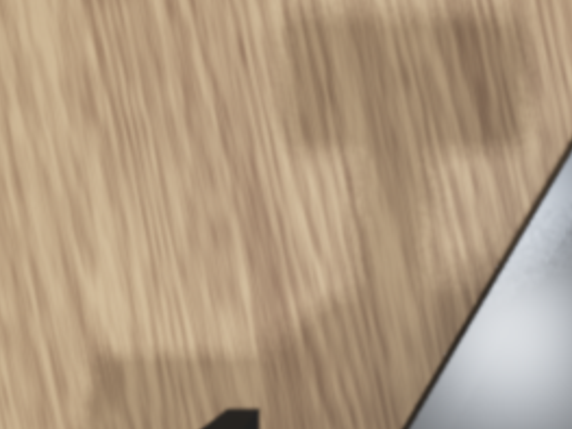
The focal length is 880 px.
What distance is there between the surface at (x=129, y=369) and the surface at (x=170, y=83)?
5.7 centimeters.
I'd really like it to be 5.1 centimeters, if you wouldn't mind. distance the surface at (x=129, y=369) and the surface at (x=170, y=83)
5.7 centimeters.
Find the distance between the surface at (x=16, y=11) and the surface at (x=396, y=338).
9.9 centimeters.
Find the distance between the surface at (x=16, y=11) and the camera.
18.4 centimeters.
